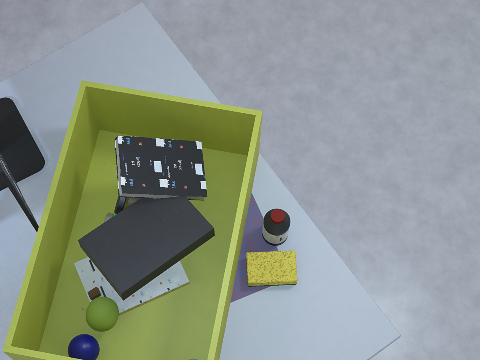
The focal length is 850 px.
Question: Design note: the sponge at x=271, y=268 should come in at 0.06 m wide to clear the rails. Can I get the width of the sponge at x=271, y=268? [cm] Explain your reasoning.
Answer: Depth: about 189.6 cm
Endpoints: (271, 251), (272, 285)
Span in pixels = sqrt((272 - 271)^2 + (285 - 251)^2) = 34 px
Actual span = depth * span in pixels / focal length = 189.6 * 34 / 850 = 7.6 cm
